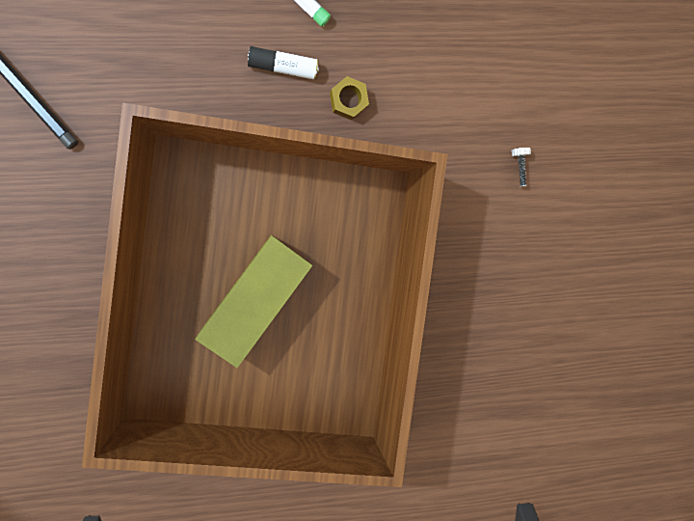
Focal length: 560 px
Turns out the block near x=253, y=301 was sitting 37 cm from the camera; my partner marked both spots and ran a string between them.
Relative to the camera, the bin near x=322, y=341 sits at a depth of 41 cm.
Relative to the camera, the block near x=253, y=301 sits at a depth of 37 cm.
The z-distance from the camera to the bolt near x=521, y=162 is 42 cm.
